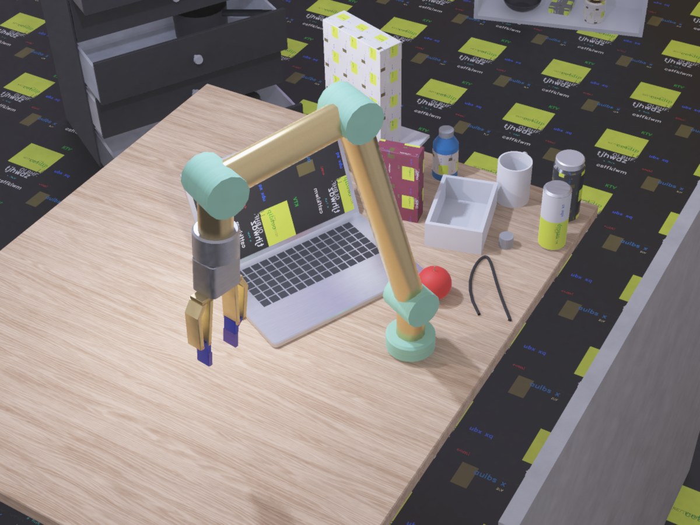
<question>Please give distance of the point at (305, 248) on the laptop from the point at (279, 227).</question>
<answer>I get 0.06 m.</answer>
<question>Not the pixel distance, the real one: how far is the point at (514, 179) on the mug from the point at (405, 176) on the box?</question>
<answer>Roughly 0.22 m.</answer>
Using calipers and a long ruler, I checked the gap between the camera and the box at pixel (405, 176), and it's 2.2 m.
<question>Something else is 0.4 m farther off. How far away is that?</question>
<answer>It works out to 2.6 m.</answer>
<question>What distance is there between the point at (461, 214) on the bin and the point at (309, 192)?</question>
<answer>0.31 m</answer>
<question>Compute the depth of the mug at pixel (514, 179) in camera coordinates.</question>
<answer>2.25 m.</answer>
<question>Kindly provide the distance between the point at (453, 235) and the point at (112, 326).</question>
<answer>Straight line: 0.65 m.</answer>
